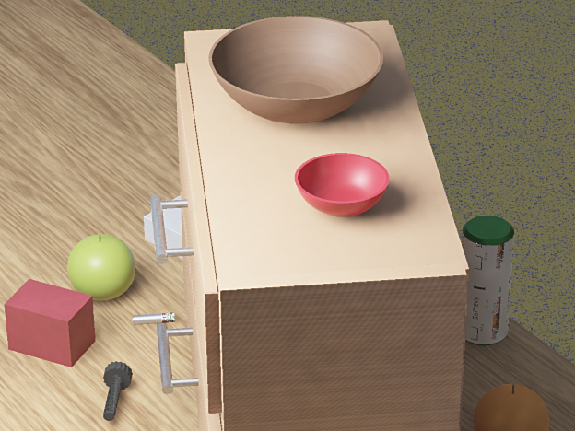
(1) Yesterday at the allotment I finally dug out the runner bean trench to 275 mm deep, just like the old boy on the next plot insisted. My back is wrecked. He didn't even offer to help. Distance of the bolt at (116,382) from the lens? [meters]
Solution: The depth is 2.16 m.
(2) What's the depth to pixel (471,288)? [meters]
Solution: About 2.2 m.
